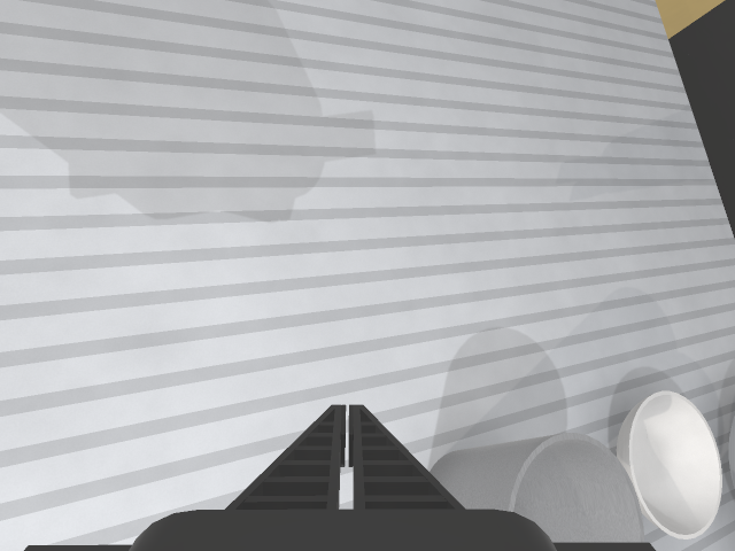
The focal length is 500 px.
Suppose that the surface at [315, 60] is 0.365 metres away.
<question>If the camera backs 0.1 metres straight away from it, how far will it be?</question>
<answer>0.465 metres</answer>
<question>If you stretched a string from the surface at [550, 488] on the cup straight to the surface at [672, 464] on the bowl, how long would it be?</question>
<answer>0.177 metres</answer>
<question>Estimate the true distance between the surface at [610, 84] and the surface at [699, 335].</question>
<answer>0.267 metres</answer>
